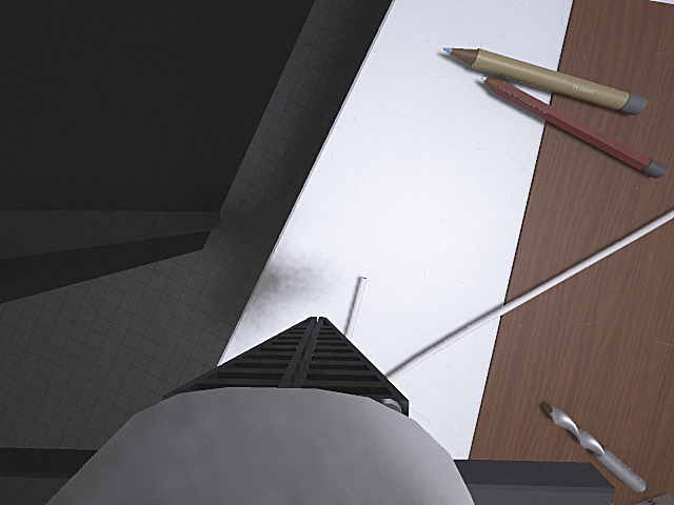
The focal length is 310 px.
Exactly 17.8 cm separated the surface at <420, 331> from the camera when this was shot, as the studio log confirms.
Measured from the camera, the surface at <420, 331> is 17.8 cm away.
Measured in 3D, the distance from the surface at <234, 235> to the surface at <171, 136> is 34.2 cm.
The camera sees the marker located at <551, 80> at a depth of 15.2 cm.
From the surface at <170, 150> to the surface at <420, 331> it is 43.4 cm.
